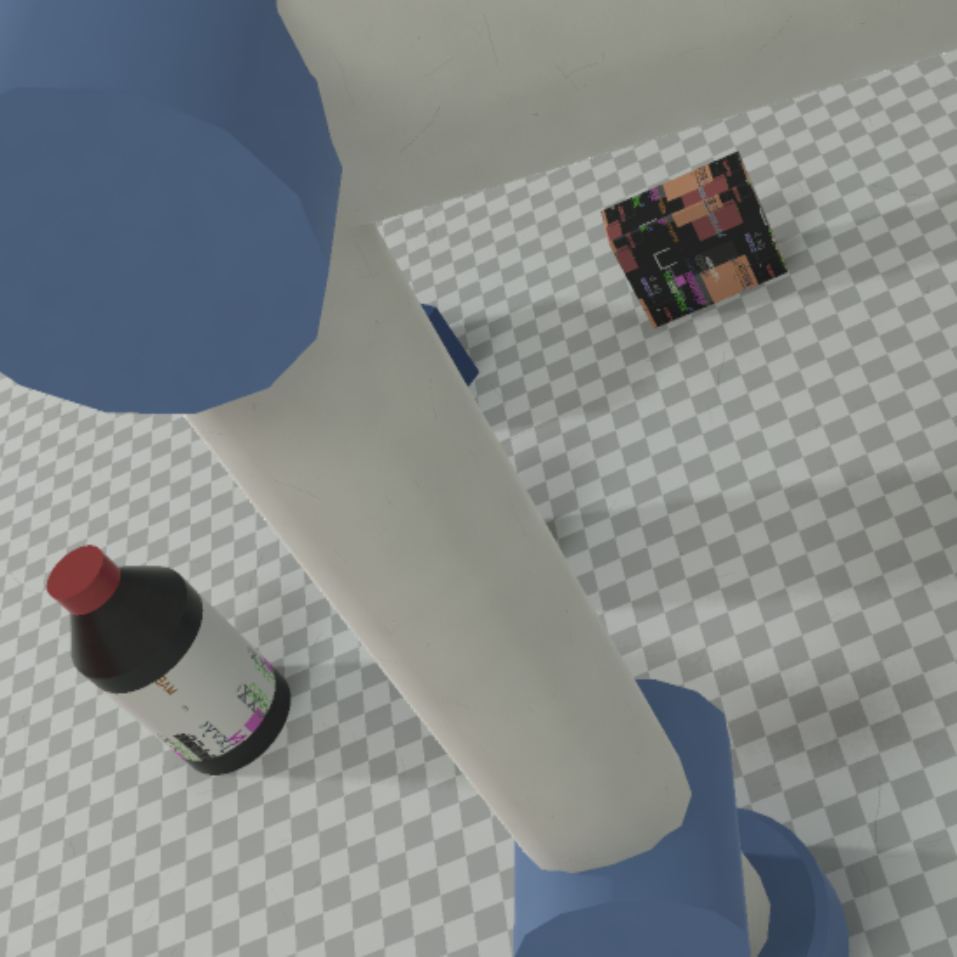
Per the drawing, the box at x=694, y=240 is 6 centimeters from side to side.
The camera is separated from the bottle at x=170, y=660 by 55 centimeters.
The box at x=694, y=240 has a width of 6 centimeters.
